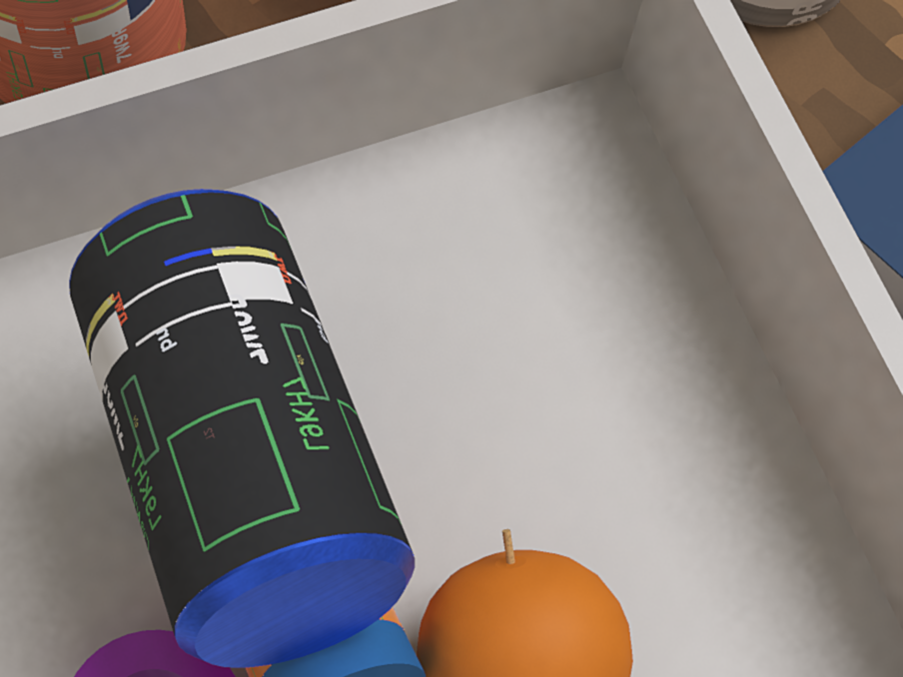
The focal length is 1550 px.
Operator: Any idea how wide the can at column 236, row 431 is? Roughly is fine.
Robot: 6 cm.
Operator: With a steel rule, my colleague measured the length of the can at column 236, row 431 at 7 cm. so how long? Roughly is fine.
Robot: 7 cm.
